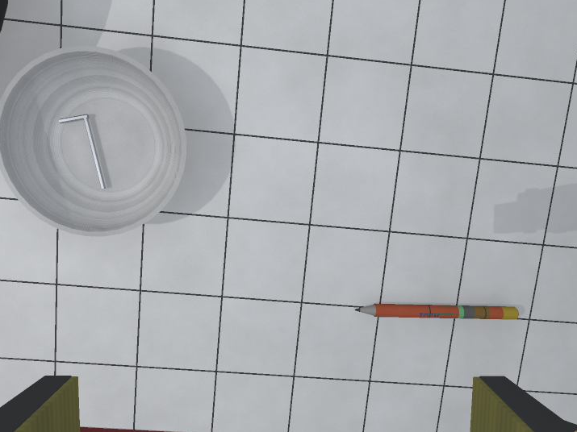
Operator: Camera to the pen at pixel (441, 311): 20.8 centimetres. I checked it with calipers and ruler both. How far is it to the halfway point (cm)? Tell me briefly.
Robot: It works out to 10.4 centimetres.
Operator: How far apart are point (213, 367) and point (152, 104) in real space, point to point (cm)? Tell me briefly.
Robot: A straight line from point (213, 367) to point (152, 104) would be 13.7 centimetres long.
